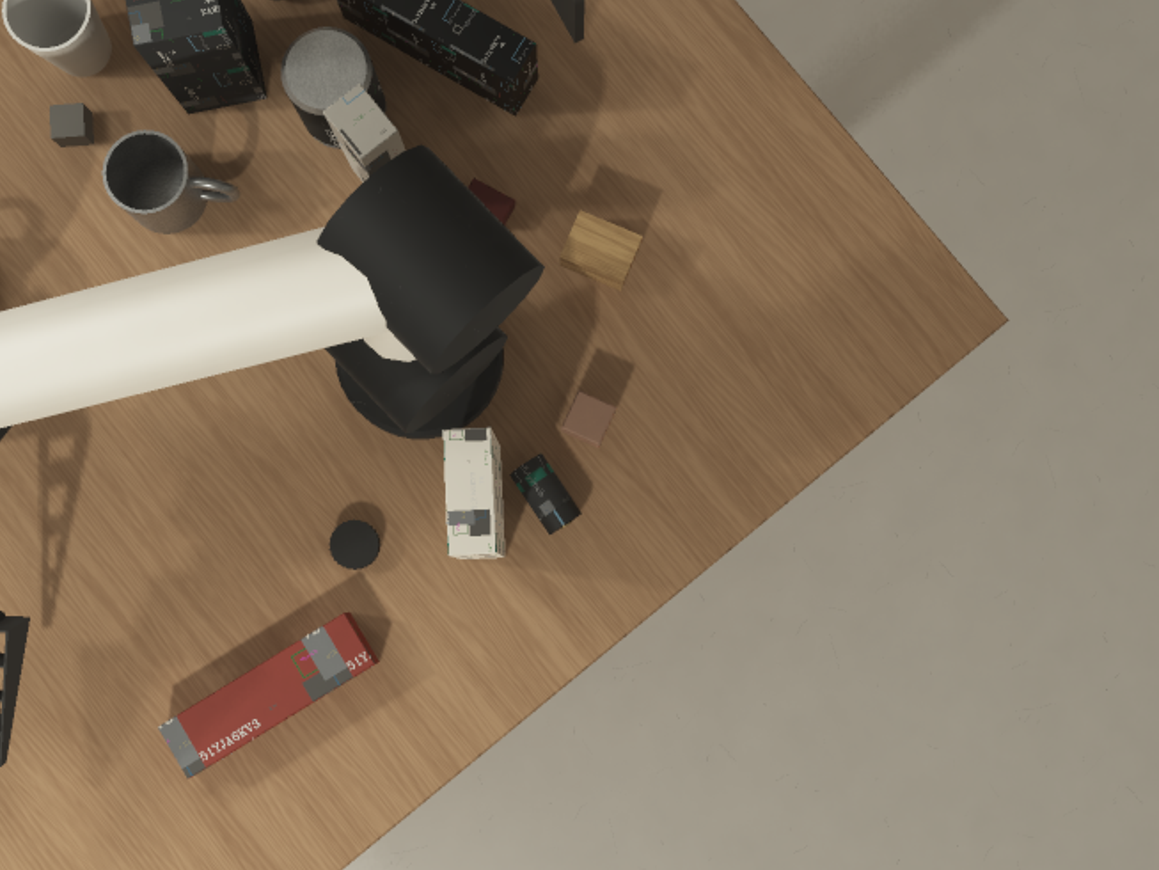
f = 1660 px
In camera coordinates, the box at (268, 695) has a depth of 1.36 m.
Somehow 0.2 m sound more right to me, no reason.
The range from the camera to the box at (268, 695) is 1.36 m.
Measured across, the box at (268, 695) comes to 0.05 m.
